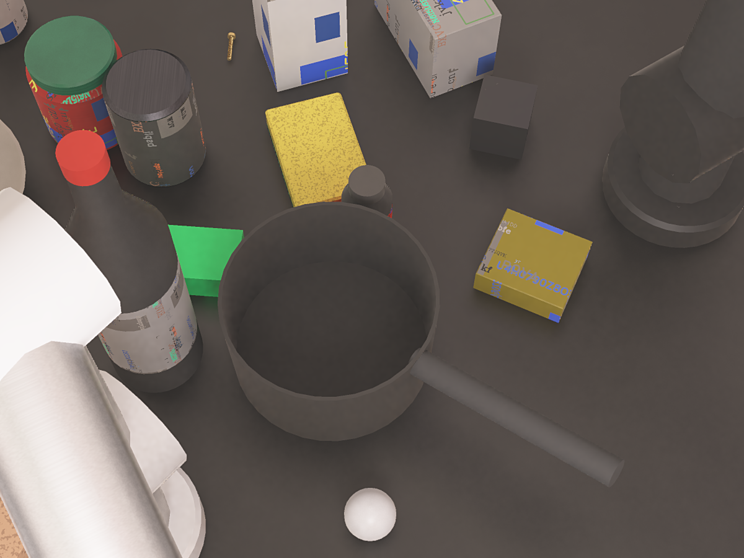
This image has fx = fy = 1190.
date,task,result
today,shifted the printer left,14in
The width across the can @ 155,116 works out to 3in.
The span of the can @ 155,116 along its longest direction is 5in.
